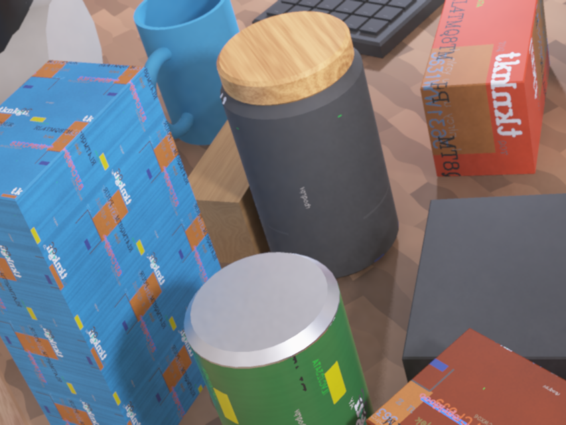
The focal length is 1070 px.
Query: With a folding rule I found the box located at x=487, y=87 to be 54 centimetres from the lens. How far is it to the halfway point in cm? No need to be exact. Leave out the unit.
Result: 27
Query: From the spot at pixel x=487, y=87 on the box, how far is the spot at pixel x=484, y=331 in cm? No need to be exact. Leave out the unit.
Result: 16
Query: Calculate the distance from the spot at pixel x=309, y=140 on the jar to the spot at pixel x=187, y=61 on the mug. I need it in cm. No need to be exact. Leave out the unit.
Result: 17
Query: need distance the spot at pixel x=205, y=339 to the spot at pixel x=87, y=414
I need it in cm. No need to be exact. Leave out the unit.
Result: 12
